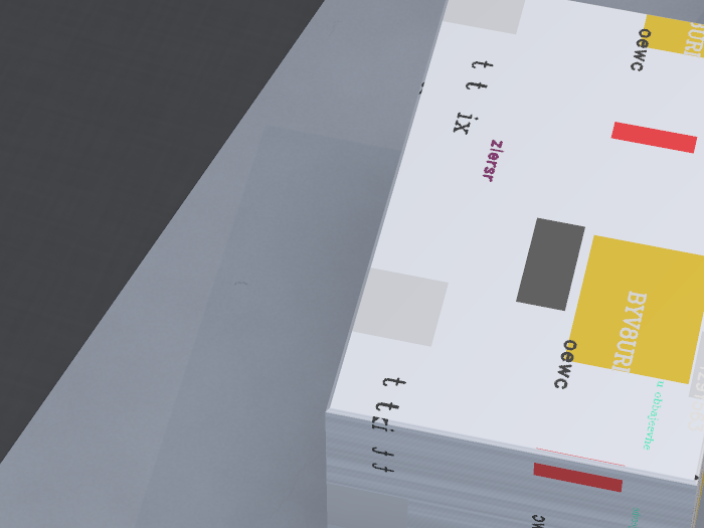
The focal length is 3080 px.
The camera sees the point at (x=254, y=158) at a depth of 75.4 cm.
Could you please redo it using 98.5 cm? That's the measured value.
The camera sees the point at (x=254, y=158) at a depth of 98.5 cm.
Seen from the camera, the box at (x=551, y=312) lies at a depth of 84.1 cm.
